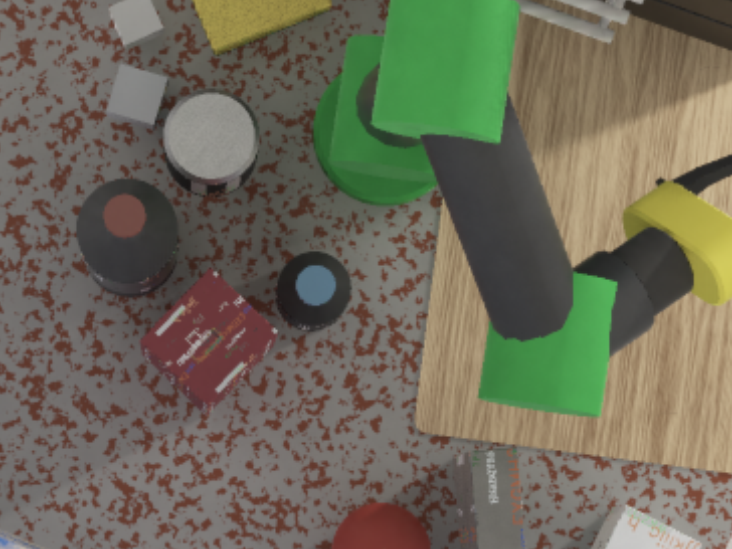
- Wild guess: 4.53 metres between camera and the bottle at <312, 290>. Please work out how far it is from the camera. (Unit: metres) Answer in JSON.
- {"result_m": 3.01}
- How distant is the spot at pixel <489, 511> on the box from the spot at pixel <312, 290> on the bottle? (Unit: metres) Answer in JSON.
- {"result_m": 0.22}
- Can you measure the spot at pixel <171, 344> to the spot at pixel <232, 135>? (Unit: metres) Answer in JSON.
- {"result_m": 0.19}
